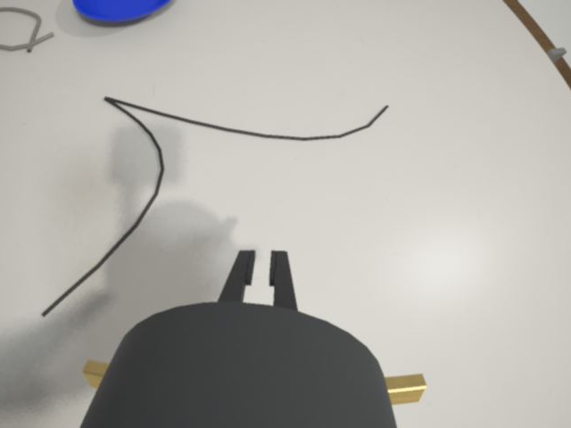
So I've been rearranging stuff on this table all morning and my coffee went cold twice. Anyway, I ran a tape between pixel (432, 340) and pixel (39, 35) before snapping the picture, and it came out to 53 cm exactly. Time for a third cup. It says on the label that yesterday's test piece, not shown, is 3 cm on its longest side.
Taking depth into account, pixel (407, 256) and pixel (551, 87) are 60 cm apart.
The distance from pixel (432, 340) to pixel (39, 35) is 53 cm.
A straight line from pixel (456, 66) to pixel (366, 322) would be 40 cm long.
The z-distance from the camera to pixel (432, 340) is 28 cm.
